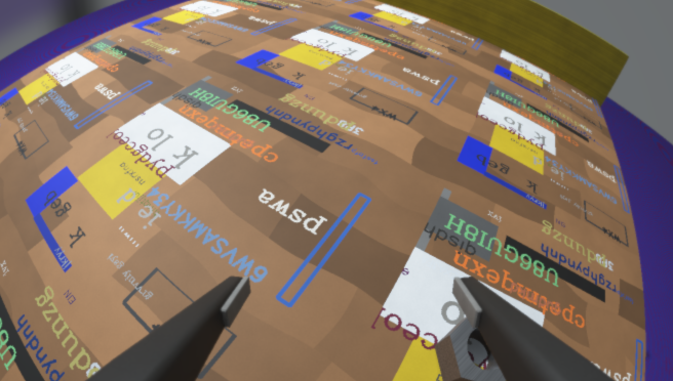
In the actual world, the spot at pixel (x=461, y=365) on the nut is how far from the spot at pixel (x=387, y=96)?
25.7 centimetres.
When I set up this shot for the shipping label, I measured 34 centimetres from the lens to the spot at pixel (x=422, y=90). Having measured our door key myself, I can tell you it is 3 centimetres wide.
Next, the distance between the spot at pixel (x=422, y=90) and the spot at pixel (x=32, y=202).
39.1 centimetres.
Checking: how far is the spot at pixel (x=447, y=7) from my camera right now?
53.2 centimetres.
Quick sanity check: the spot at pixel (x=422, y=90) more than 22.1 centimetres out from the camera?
Yes.
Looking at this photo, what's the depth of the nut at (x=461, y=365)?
13 centimetres.
